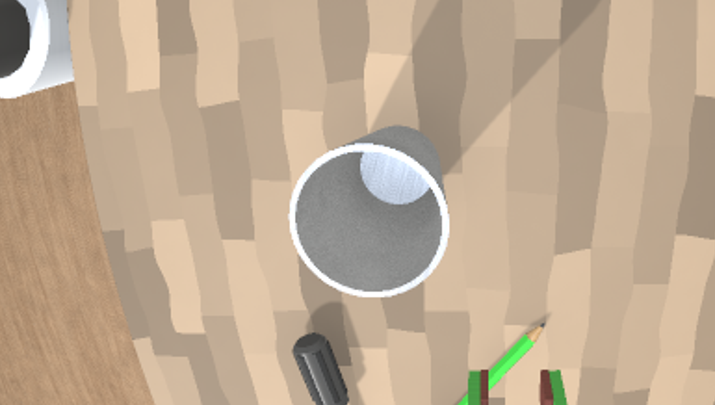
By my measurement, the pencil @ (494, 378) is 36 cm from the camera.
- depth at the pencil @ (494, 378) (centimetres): 36
